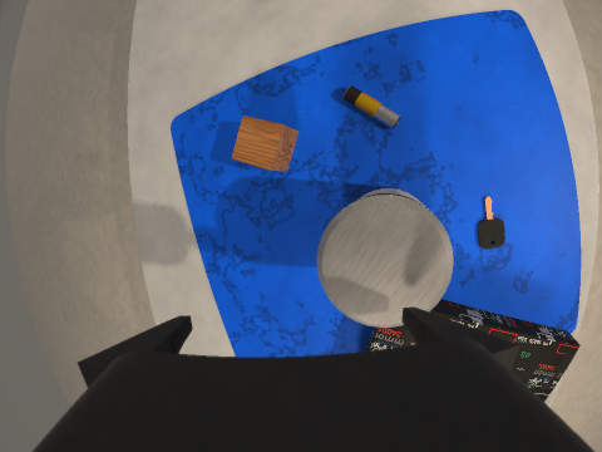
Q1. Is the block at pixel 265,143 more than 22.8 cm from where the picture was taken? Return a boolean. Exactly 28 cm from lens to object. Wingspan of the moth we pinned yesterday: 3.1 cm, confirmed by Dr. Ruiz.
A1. True.

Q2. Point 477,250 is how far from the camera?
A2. 27.4 cm.

